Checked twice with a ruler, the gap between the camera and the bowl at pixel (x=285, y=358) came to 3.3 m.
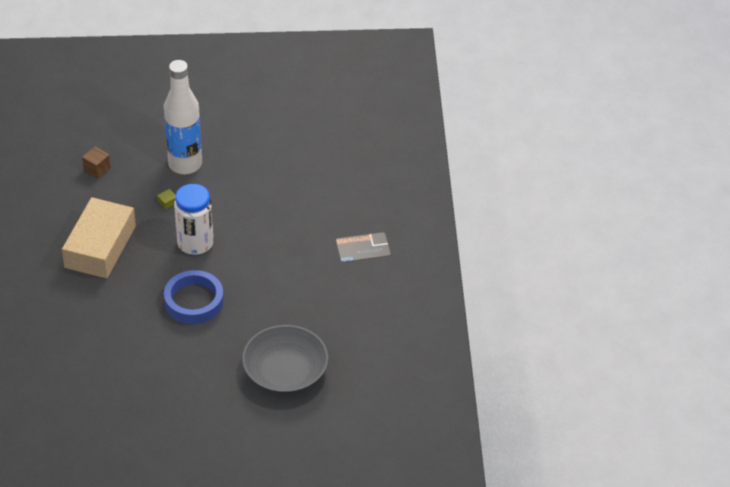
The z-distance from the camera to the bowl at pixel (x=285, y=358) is 3.3 m.
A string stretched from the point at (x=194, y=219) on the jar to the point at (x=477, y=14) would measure 1.92 m.
